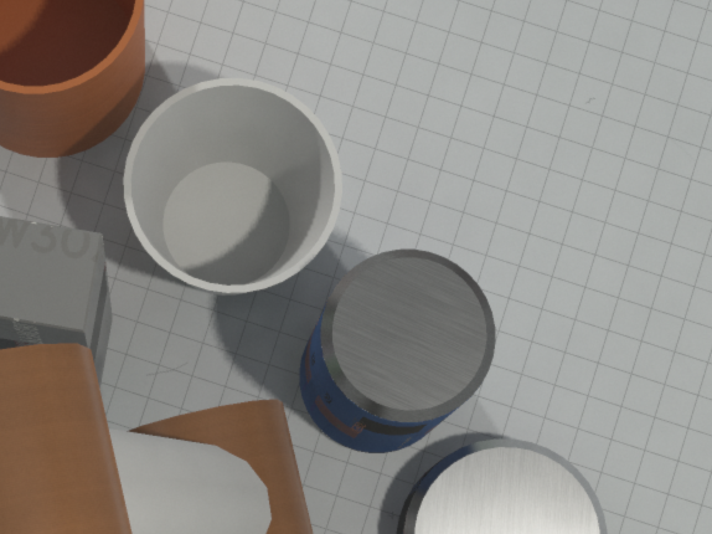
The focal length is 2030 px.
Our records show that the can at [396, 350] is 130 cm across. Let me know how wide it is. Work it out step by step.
130 cm can't be right, so I'll go by the picture.
Distance ≈ 76.2 cm
Edge pixels: (338, 283), (447, 415)
Size in pixels = √((447 − 338)² + (415 − 283)²) = 171 px
Actual size = distance × size in pixels / focal length = 76.2 × 171 / 2030 = 6.4 cm
